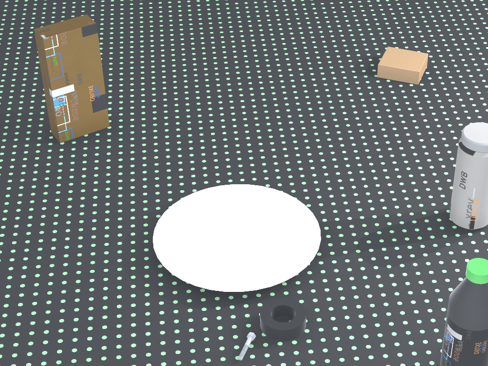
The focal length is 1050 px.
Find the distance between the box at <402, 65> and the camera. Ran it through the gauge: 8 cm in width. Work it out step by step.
Actual span = 8.0 cm (given)
Edge pixels: (380, 61), (425, 69)
Span in pixels = sqrt((425 - 380)^2 + (69 - 61)^2) = 46 px
Distance = focal length * actual span / span in pixels = 1050 * 8.0 / 46 = 182.6 cm
